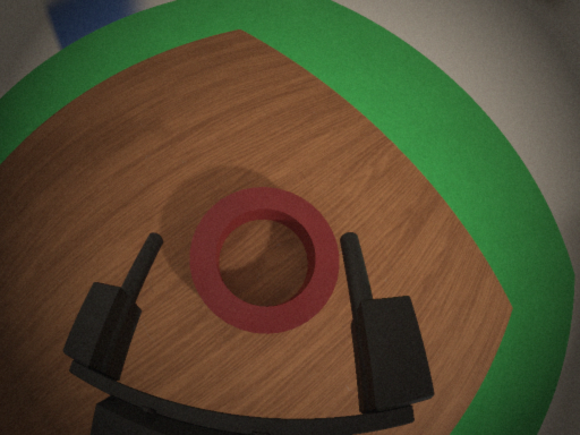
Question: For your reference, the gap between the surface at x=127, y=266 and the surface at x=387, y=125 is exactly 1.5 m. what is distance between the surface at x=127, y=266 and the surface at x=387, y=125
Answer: 1.5 m

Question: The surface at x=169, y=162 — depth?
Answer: about 0.155 m

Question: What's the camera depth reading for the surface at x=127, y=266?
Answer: about 0.122 m

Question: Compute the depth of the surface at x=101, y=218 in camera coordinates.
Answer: about 0.128 m

